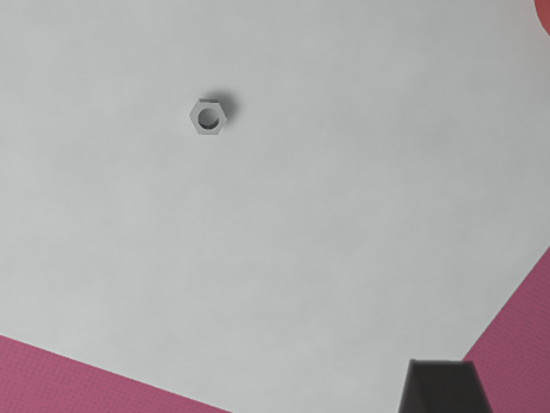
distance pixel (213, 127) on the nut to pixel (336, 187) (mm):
94
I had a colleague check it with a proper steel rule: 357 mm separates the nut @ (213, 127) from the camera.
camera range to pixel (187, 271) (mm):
397
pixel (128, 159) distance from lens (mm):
362
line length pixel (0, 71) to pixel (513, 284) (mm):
382
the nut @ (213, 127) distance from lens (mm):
357
